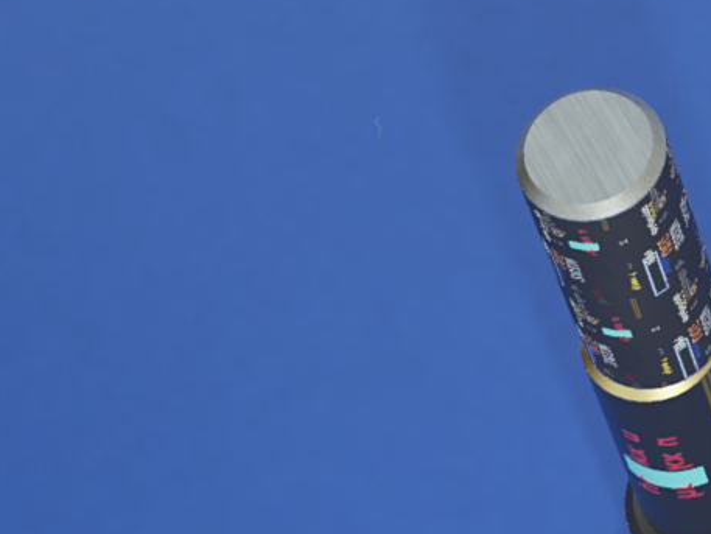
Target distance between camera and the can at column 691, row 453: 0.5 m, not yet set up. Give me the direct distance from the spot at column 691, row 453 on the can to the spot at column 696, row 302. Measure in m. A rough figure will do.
Roughly 0.1 m

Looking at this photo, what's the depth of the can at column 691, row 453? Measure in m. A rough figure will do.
Roughly 1.9 m

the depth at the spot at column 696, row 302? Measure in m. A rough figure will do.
Roughly 1.8 m

